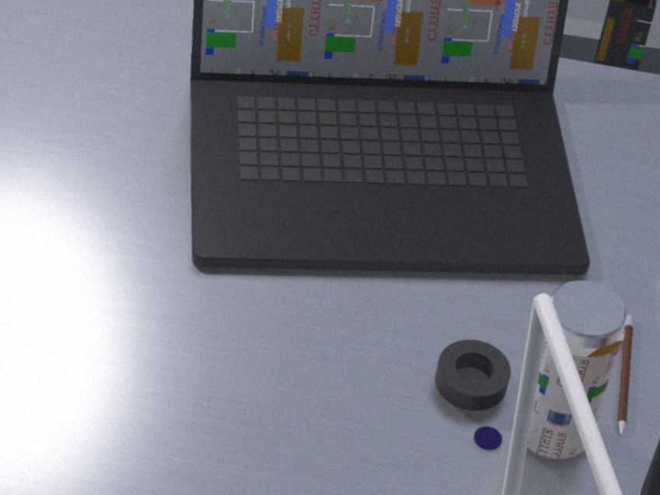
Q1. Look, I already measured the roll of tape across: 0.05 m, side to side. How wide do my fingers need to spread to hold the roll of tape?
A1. 0.05 m

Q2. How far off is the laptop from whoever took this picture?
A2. That's 1.46 m.

